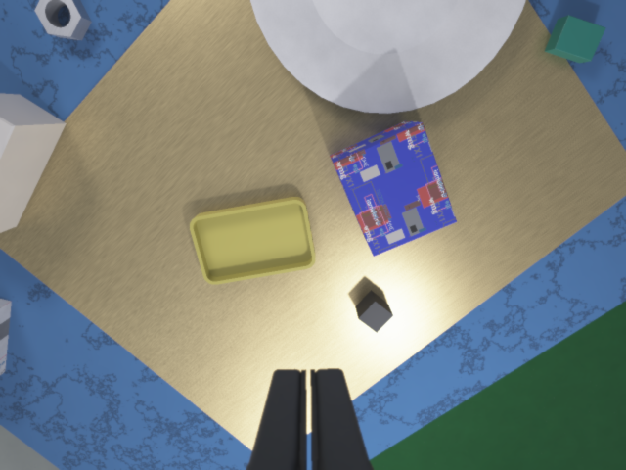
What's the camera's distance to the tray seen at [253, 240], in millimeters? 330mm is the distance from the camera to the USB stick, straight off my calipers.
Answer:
392mm
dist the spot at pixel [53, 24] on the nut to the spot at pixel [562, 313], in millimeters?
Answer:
566mm
